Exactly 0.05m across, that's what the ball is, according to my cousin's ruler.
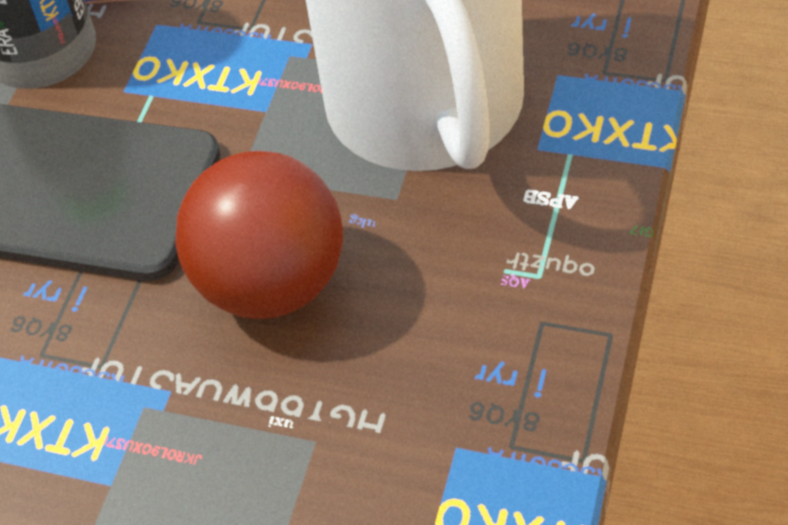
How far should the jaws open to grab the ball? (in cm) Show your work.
Real size: about 5.0 cm (your figure)
So the width is 5.0 cm.
